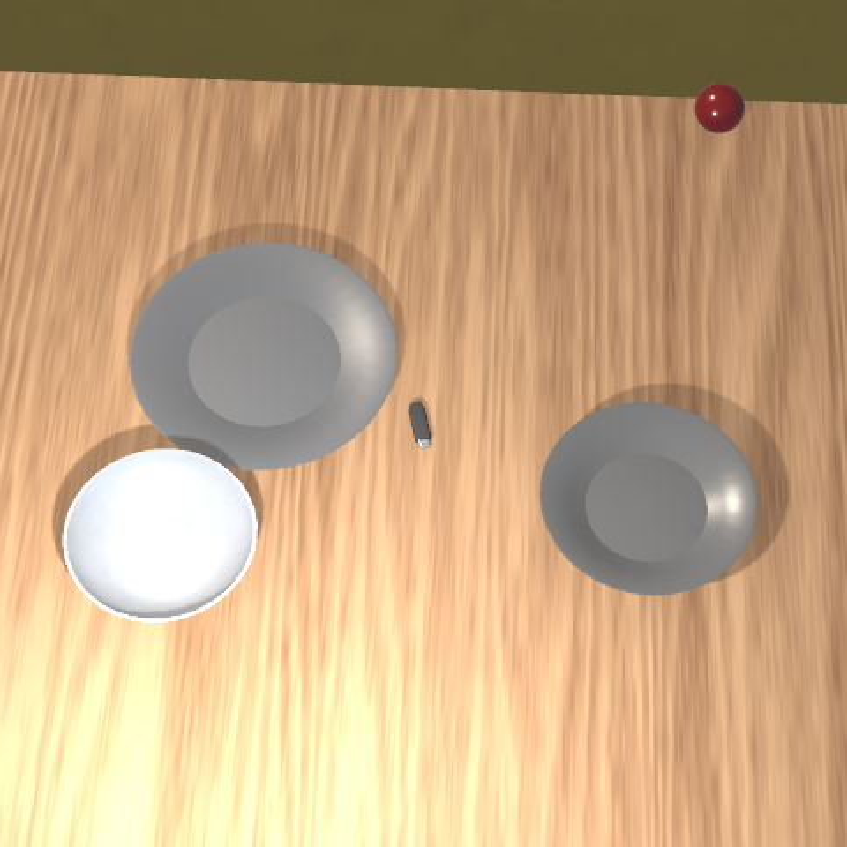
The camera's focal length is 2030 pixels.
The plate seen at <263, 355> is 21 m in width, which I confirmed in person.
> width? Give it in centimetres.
That 21 m doesn't fit this picture. I'd estimate 21 centimeters.
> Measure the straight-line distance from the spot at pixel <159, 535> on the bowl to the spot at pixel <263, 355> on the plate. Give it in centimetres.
About 18 centimeters apart.
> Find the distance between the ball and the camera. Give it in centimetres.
About 171 centimeters from the camera.
